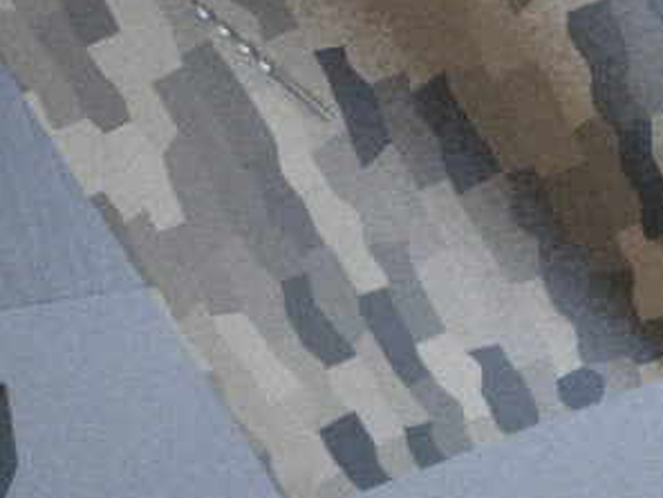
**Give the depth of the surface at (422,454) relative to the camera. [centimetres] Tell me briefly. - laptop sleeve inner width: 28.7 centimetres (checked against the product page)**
The depth is 41.8 centimetres.

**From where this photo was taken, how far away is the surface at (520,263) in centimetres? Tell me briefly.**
Roughly 38 centimetres.

